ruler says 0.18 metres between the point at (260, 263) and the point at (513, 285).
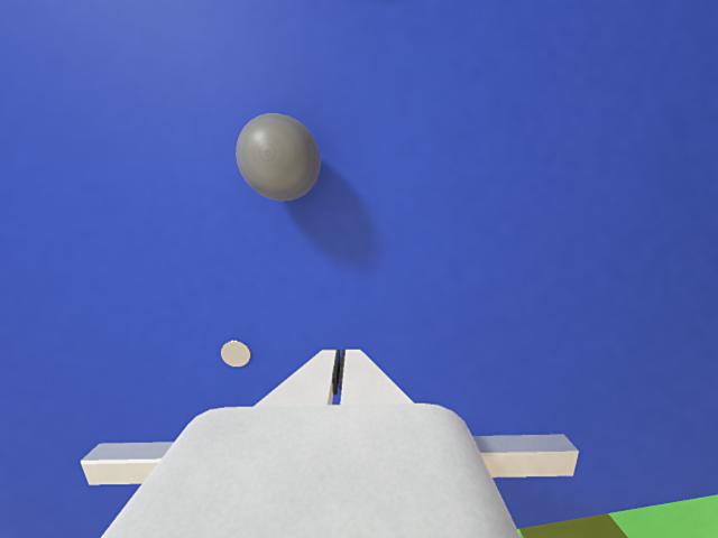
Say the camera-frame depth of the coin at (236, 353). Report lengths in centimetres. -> 19.4 cm
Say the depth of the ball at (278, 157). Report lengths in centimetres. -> 12.3 cm
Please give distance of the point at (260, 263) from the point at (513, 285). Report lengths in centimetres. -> 18 cm
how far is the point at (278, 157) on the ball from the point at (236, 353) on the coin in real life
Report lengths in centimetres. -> 14.7 cm
